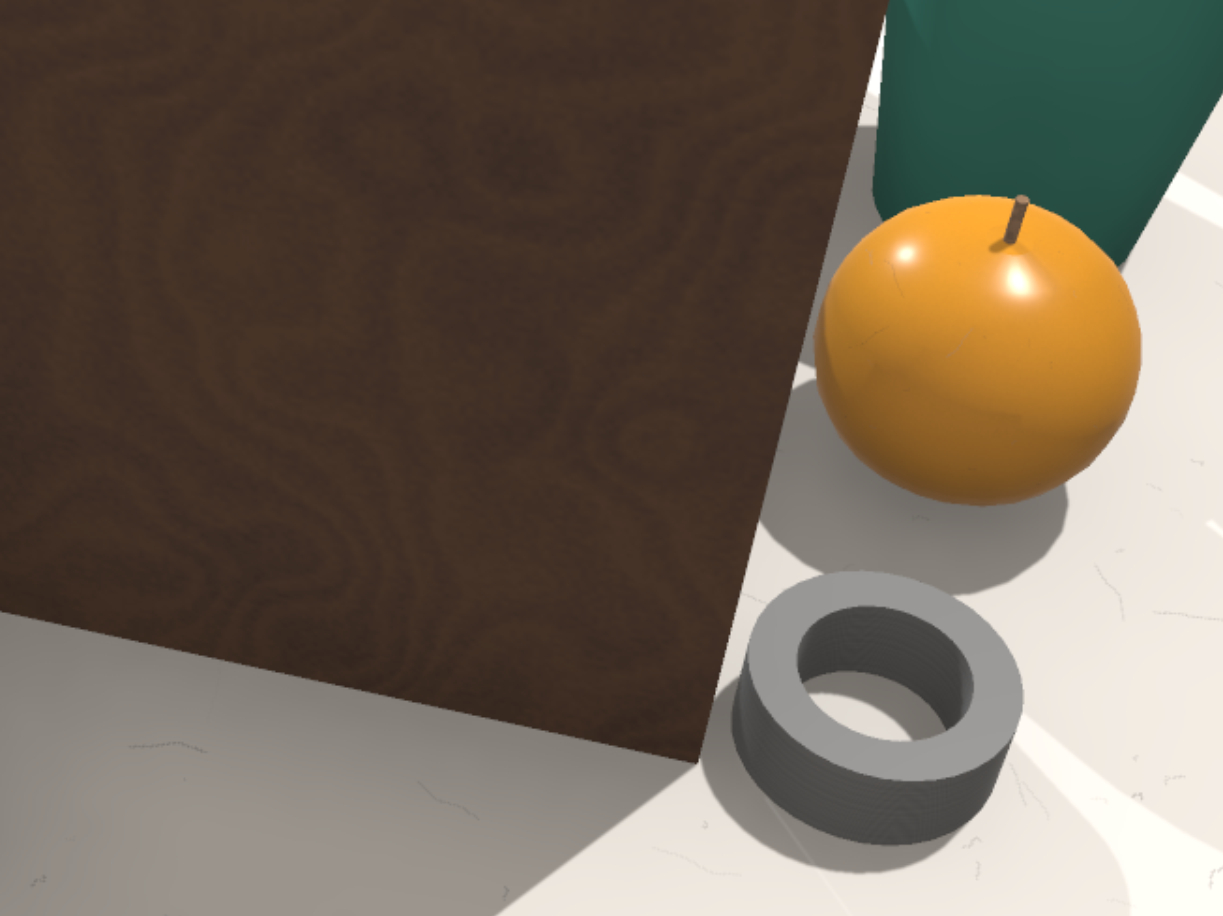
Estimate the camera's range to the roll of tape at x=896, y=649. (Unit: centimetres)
47.6 centimetres
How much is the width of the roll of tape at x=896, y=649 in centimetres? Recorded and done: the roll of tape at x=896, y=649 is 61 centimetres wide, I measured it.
Roughly 4.8 centimetres. The 61 centimetres figure must have the wrong number or unit.
